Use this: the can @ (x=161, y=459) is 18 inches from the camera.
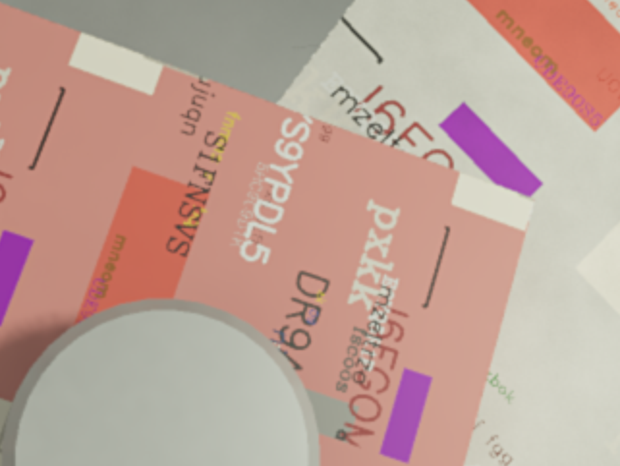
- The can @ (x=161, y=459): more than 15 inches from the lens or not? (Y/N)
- Y.
